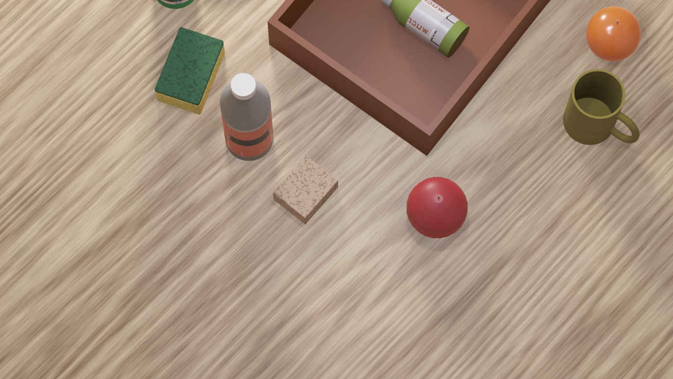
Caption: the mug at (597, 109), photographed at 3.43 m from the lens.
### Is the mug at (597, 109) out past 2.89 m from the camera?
yes

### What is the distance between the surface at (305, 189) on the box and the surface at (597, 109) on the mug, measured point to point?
approximately 0.56 m

